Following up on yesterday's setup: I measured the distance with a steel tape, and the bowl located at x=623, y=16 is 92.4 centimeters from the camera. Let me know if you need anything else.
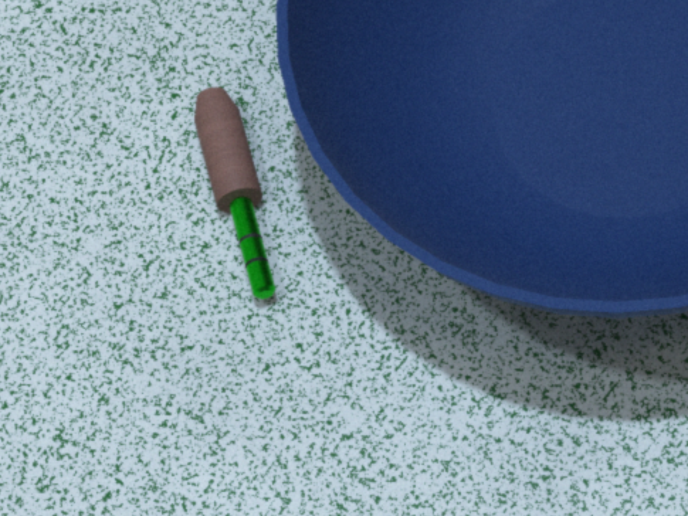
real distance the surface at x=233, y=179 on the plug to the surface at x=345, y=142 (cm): 4.2
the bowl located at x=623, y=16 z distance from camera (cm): 92.4
